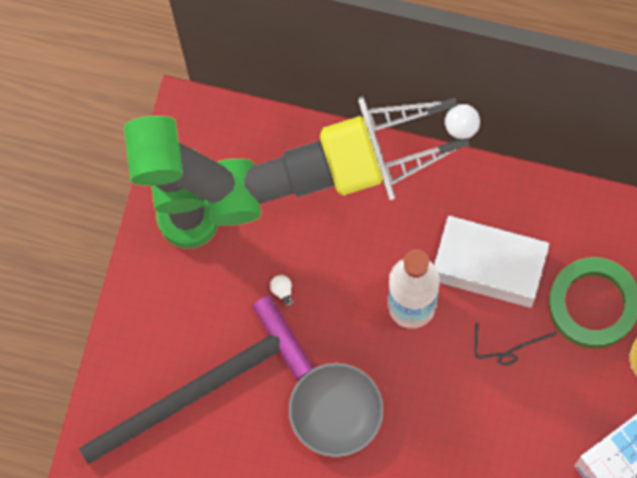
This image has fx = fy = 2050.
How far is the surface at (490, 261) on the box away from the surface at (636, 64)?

0.3 m.

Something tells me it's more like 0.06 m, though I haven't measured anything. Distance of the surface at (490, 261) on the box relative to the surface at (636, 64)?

0.3 m.

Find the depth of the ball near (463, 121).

2.37 m.

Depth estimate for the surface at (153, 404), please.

2.56 m.

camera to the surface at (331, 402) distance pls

2.57 m.

